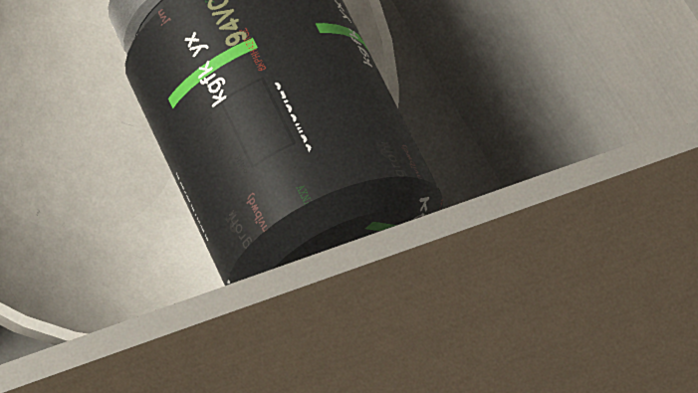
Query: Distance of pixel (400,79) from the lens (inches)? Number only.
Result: 41.5
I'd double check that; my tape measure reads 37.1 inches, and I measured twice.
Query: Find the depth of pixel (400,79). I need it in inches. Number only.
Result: 37.1
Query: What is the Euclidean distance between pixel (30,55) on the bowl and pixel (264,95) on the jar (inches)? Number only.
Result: 3.9
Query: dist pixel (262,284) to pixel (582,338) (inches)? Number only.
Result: 3.9
